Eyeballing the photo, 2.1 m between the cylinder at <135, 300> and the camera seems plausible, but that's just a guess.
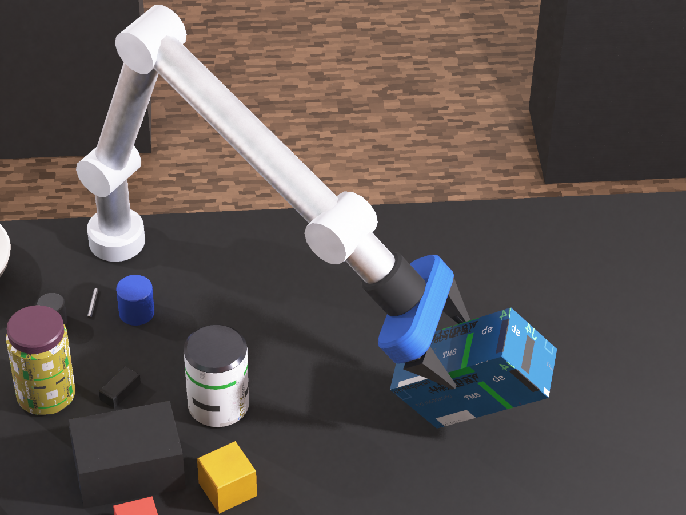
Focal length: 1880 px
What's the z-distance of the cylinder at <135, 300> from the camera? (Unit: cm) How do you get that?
Real span ≈ 4.4 cm
Opposite edges: (117, 302), (152, 298)
Span in the image = √((152 - 117)² + (302 - 298)²) = 35 px
Distance = focal length × real span / span in the image = 1880 × 4.4 / 35 = 236.3 cm
